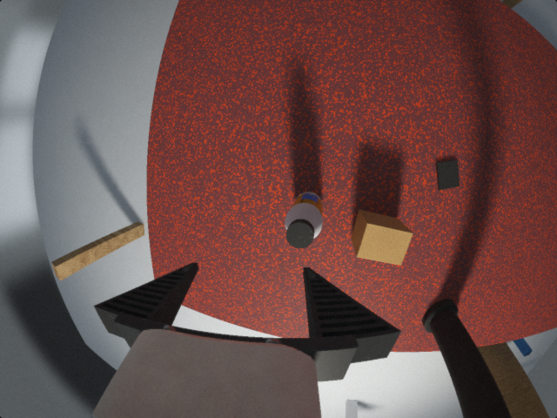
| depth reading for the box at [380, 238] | 27.4 cm |
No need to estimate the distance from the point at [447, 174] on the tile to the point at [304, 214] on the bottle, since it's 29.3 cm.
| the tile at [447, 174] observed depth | 30.9 cm |
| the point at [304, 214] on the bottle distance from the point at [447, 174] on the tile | 29.3 cm |
